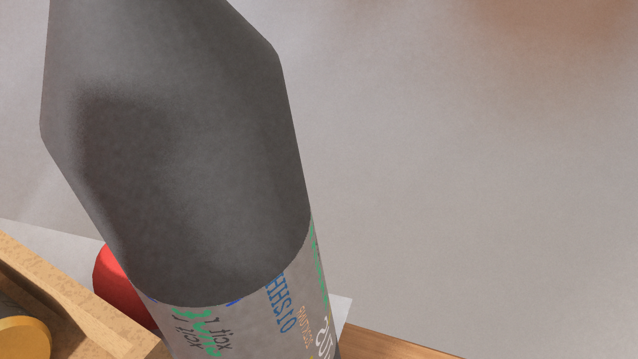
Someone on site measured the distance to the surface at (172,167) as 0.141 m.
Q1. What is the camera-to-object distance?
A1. 0.141 m.

